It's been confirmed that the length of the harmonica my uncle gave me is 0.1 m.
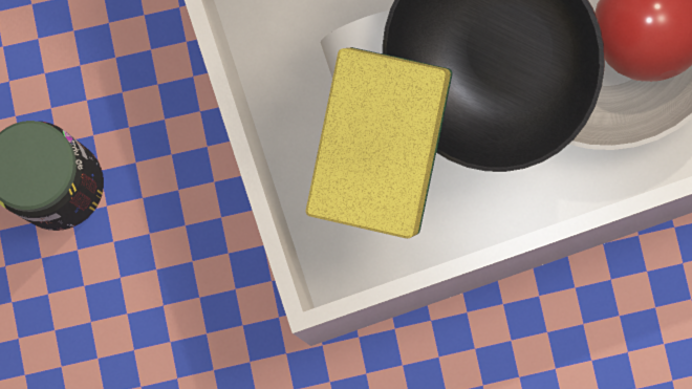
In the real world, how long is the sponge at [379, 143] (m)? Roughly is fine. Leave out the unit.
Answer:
0.1
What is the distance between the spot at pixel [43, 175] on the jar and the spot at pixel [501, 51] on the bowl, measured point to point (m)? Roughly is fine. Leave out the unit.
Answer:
0.3
